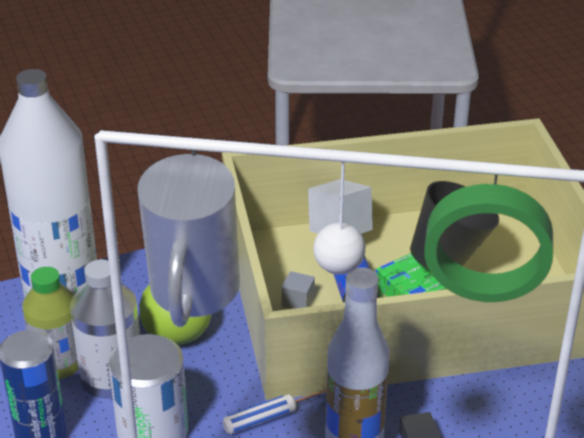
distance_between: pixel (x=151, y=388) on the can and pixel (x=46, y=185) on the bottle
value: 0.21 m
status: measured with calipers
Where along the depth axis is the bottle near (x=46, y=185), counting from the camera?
It's 1.12 m away.

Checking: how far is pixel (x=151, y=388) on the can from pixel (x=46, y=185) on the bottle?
I get 0.21 m.

